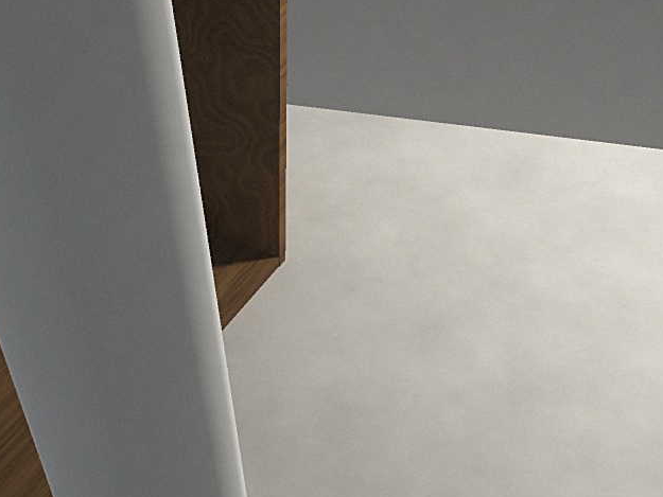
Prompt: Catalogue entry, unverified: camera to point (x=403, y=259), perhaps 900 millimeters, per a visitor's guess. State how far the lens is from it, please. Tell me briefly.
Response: 1057 millimeters.

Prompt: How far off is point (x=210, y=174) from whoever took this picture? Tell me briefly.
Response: Approximately 1026 millimeters.

